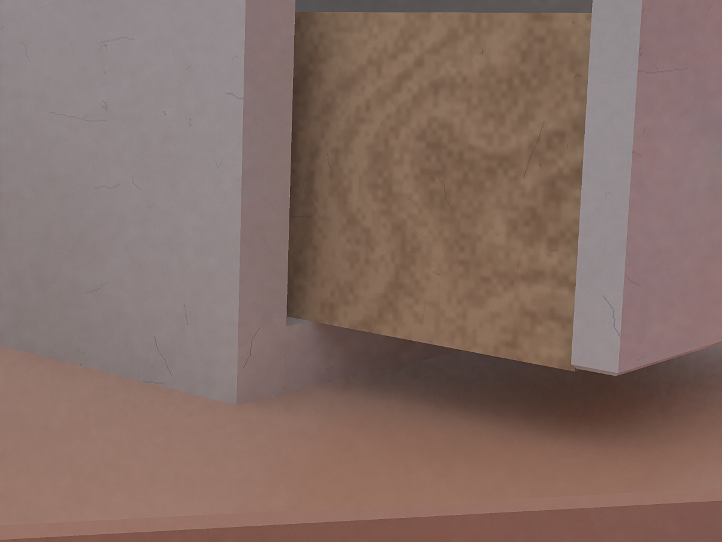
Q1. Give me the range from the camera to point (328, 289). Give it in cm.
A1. 35.6

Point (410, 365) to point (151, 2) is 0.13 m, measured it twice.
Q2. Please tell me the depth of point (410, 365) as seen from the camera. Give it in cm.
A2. 40.5

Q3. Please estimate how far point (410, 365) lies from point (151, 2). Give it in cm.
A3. 13

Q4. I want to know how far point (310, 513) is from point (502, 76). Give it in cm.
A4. 11.8

